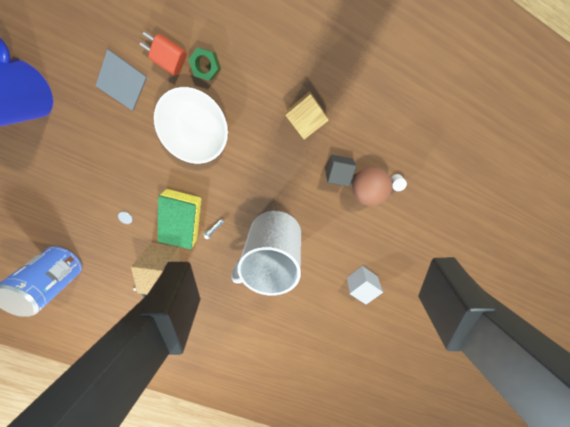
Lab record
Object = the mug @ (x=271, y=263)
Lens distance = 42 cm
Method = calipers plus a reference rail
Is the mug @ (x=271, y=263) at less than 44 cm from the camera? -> Yes
